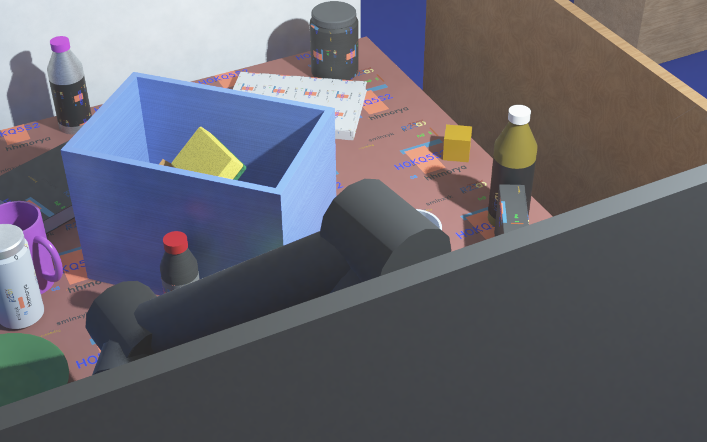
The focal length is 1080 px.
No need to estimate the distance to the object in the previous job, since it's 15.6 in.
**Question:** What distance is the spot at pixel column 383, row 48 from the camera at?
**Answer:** roughly 131 in

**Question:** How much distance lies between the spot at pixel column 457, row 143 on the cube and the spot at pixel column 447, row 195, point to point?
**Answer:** roughly 3.8 in

